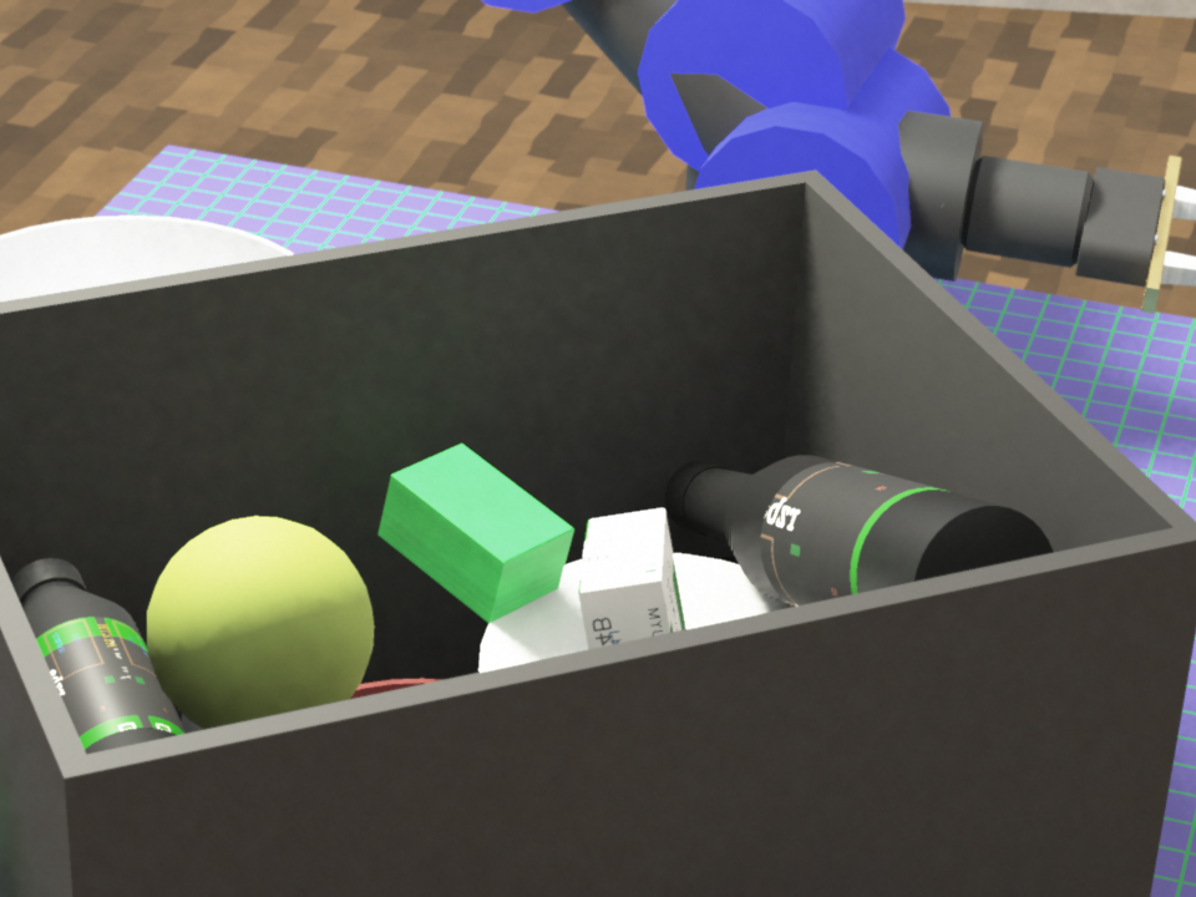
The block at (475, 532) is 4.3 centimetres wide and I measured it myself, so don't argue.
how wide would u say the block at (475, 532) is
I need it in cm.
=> 4.3 centimetres.
